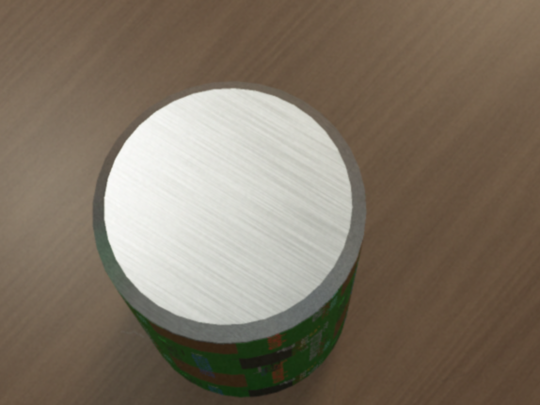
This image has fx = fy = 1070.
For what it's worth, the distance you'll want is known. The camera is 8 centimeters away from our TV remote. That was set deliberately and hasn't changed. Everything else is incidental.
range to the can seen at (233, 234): 28 centimeters.
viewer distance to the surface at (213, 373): 33 centimeters.
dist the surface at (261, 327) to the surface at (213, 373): 6 centimeters.
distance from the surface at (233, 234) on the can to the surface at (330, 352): 11 centimeters.
